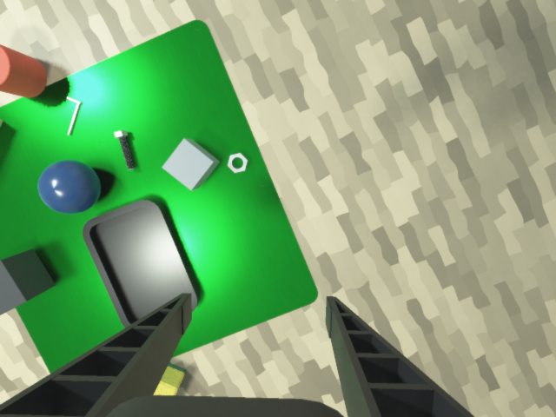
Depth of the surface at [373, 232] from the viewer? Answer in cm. The surface at [373, 232] sits 41.4cm from the camera.
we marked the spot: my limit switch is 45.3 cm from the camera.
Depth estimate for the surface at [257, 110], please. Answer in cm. The camera depth at the surface at [257, 110] is 39.7cm.
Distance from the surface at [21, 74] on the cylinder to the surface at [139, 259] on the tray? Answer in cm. The distance from the surface at [139, 259] on the tray to the surface at [21, 74] on the cylinder is 21.9cm.
